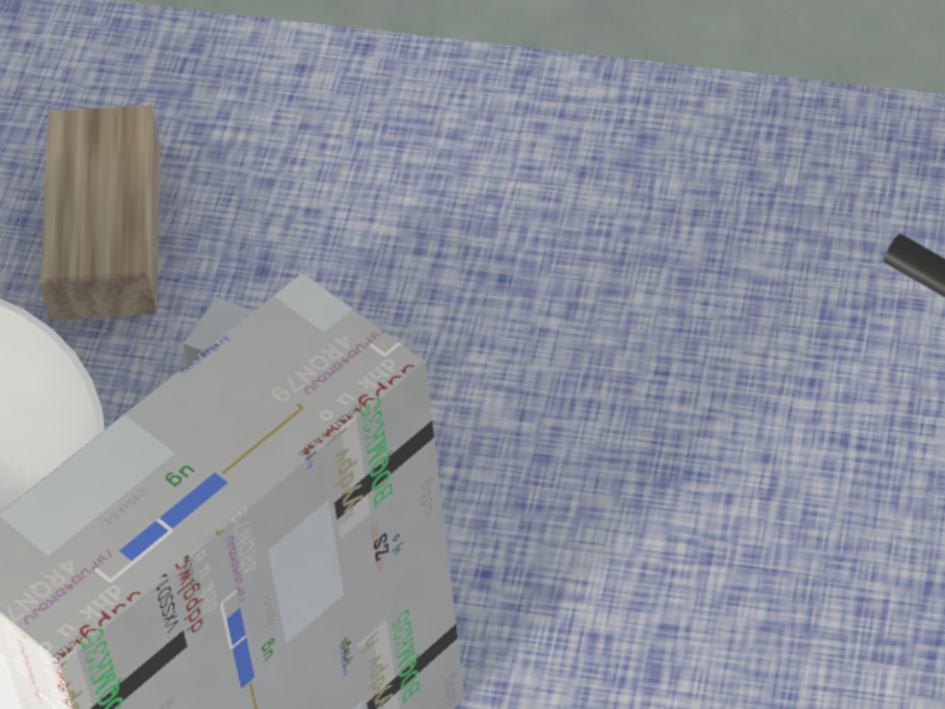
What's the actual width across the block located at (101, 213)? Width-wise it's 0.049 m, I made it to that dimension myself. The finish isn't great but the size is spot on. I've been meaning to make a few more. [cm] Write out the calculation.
Physical size ~ 4.9 cm (as stated)
No estimate is needed, so the answer is 4.9 cm.
